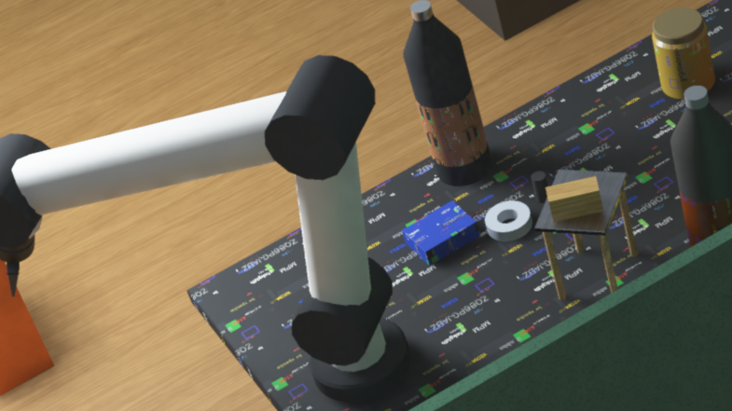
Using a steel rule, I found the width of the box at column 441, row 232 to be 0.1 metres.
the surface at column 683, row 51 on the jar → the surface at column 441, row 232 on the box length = 0.47 metres
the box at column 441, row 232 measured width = 0.1 metres
